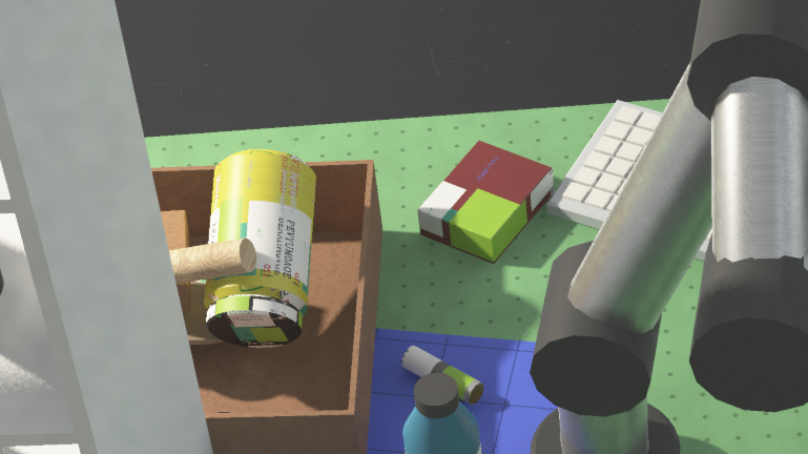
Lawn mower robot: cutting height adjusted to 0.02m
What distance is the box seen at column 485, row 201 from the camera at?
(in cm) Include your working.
Real span ≈ 9.5 cm
Opposite edges: (448, 245), (522, 157)
Apparent span = sqrt((522 - 448)^2 + (245 - 157)^2) = 115 px
Focal length ≈ 2700 px
Depth = focal length * real span / apparent span = 2700 * 9.5 / 115 = 223.0 cm
